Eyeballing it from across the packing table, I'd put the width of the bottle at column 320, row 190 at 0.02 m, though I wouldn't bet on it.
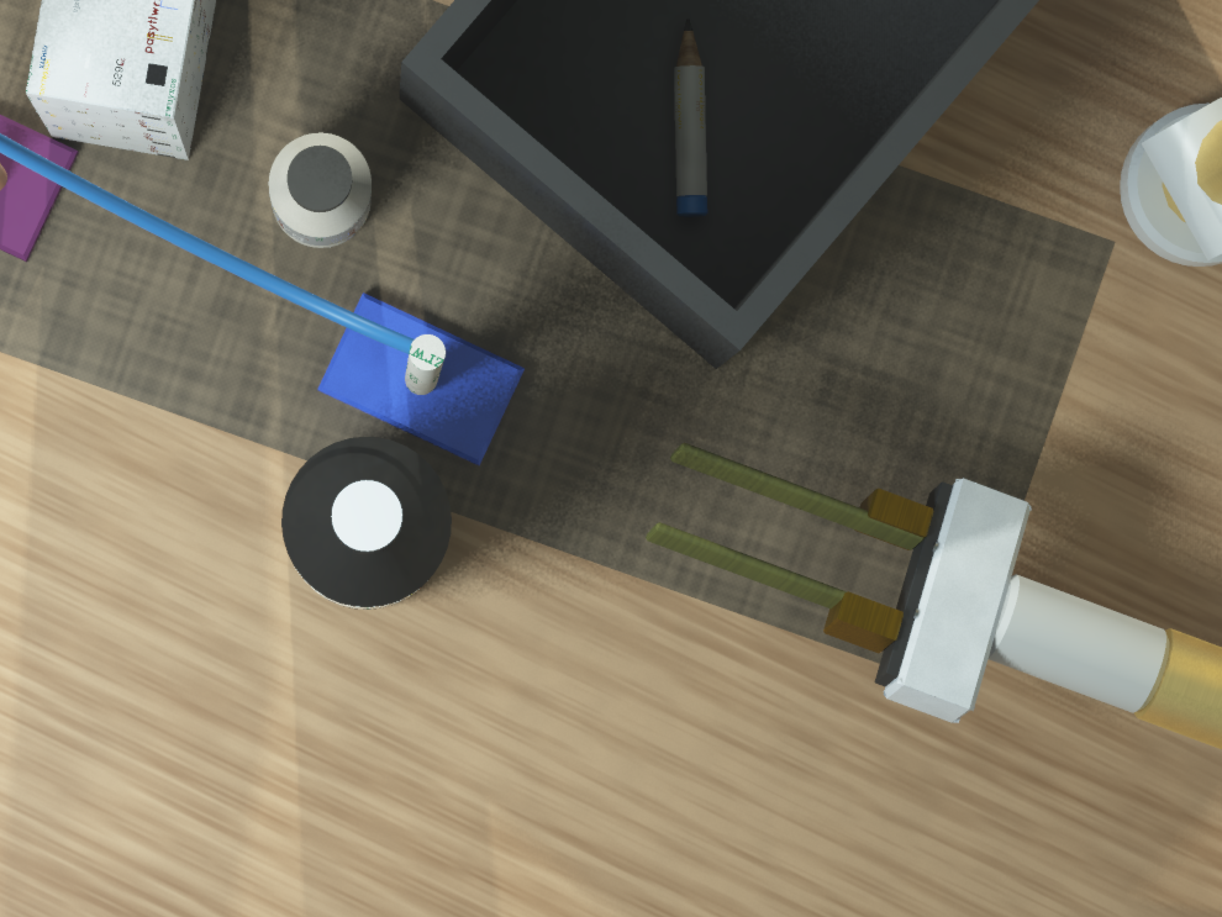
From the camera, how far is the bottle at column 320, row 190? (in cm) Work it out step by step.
Actual size ≈ 4.7 cm
Endpoints: (269, 190), (370, 190)
Size in the image = 370 − 269 = 101 px
Focal length ≈ 5600 px
Distance from the camera = focal length × actual size / size in the image = 5600 × 4.7 / 101 = 260.6 cm
